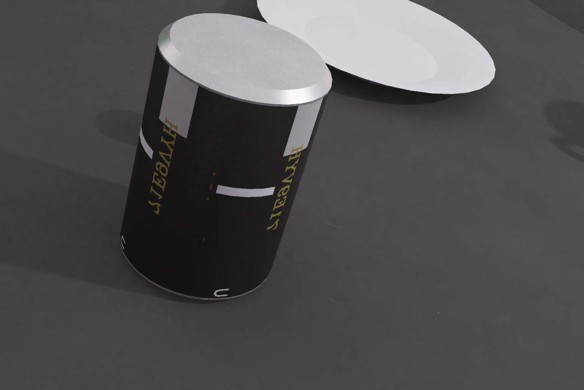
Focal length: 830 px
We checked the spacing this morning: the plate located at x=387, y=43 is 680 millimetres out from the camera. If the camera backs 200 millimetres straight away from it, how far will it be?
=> 880 millimetres
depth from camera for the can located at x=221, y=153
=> around 326 millimetres
